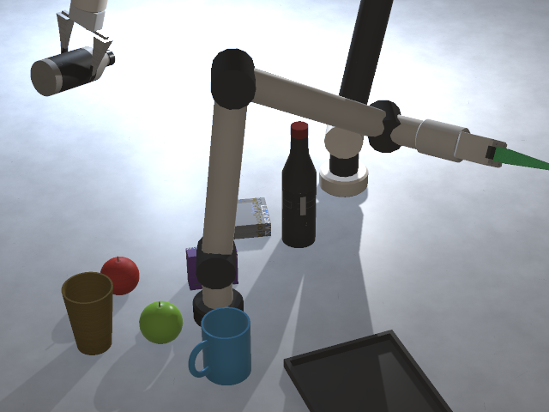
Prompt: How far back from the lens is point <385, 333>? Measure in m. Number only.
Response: 1.71

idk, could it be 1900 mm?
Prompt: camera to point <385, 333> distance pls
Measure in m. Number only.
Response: 1.71

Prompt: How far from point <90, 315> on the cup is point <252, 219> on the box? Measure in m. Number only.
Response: 0.41

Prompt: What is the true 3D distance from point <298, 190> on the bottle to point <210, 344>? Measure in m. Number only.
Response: 0.37

